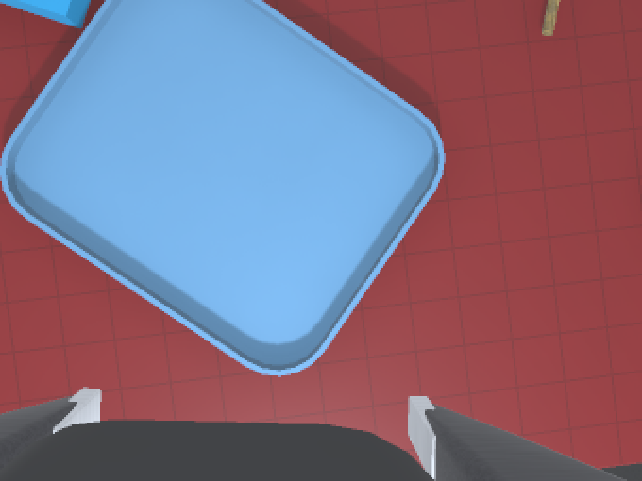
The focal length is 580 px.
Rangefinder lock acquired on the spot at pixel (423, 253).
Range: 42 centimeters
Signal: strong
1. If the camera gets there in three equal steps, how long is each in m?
0.14 m.
